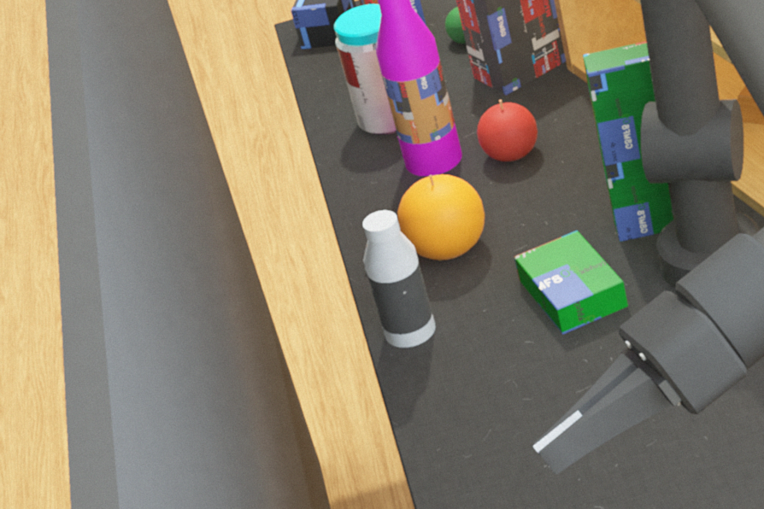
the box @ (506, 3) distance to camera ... 191 cm
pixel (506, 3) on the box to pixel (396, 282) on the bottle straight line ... 43 cm
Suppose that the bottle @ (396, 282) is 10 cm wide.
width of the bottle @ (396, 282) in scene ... 10 cm
